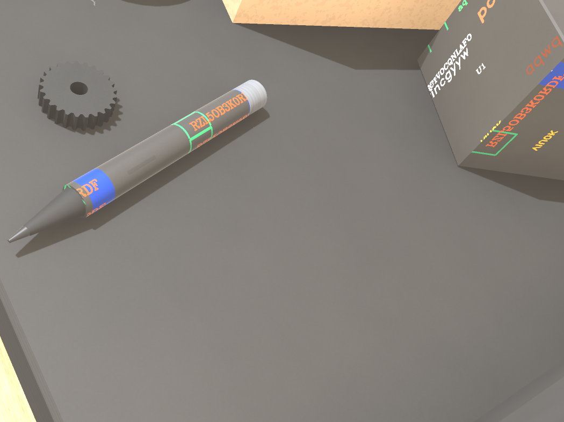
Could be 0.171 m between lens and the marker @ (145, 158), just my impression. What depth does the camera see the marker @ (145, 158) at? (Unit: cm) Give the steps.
True size ≈ 1.3 cm
Edges: (127, 150), (145, 179)
Size in the image = √((145 - 127)² + (179 - 150)²) = 34 px
Focal length ≈ 630 px
Distance = focal length × true size / size in the image = 630 × 1.3 / 34 = 24.1 cm
